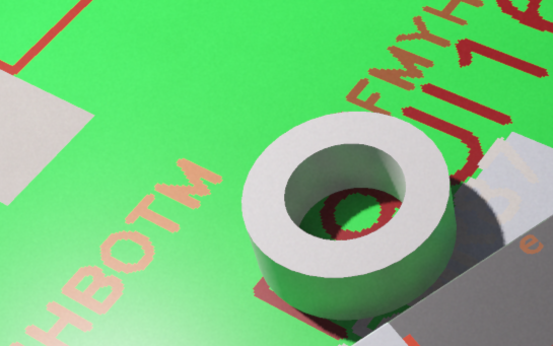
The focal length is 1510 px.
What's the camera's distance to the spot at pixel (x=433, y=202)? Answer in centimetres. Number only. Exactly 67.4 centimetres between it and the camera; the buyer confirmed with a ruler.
67.4
